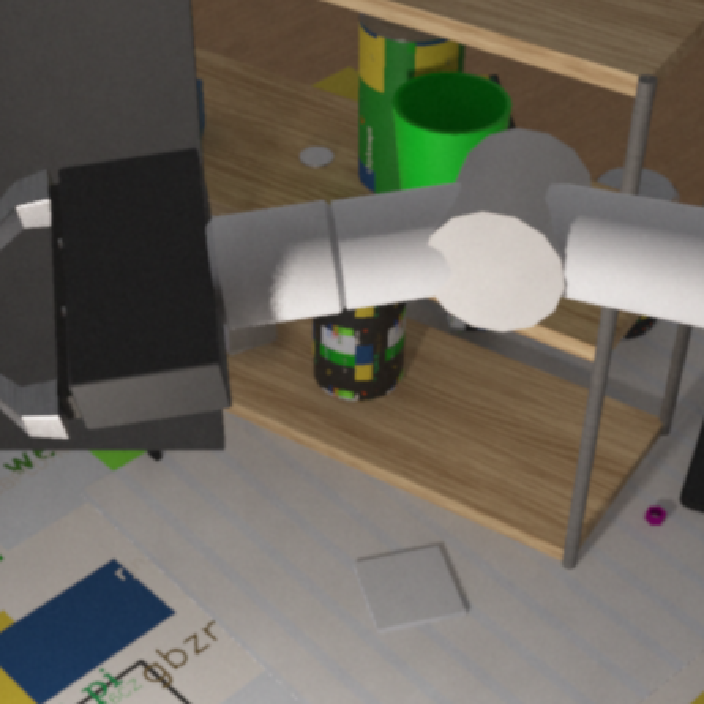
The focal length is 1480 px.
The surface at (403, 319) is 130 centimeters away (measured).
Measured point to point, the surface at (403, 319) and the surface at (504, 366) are 12.7 centimeters apart.
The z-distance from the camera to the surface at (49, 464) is 129.2 centimeters.
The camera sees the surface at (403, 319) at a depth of 130 centimeters.
